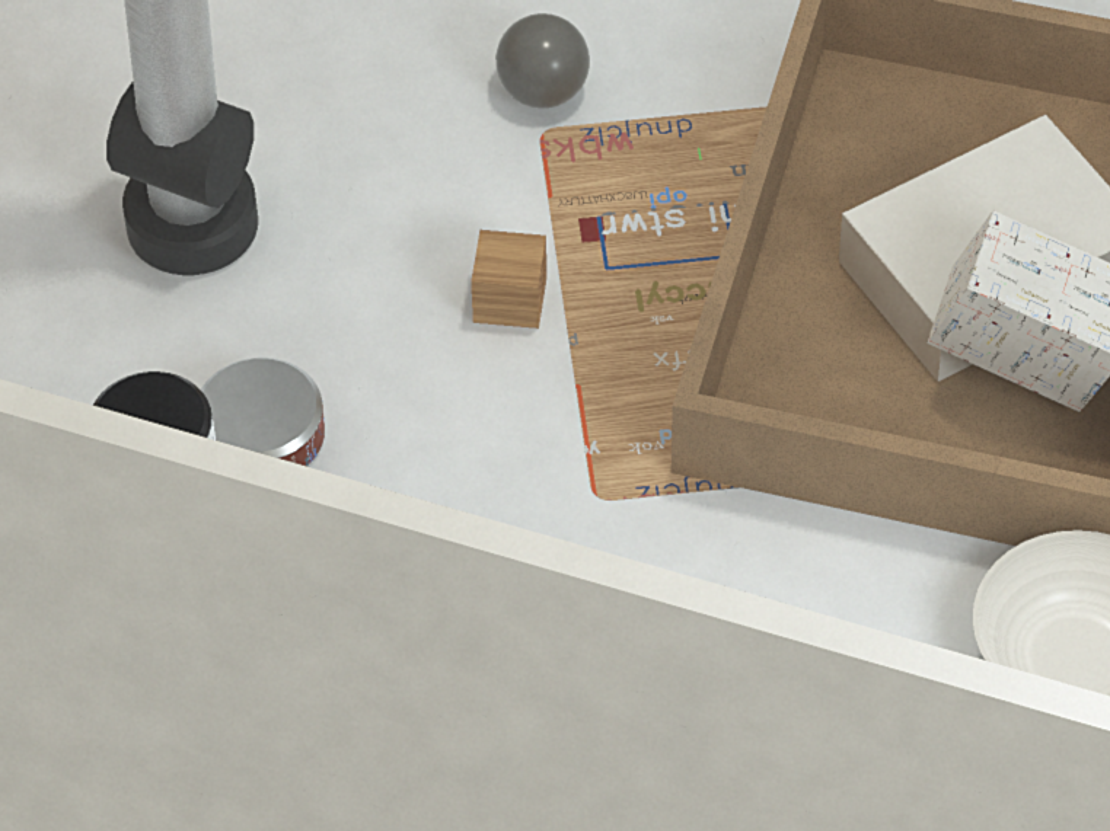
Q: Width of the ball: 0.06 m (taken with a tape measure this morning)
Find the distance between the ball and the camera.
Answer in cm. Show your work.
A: True span ≈ 6.0 cm (your figure)
Endpoints: (509, 28), (575, 93)
Apparent span = √((575 - 509)² + (93 - 28)²) = 93 px
Focal length ≈ 3910 px
Distance = focal length × true span / apparent span = 3910 × 6.0 / 93 = 252.3 cm
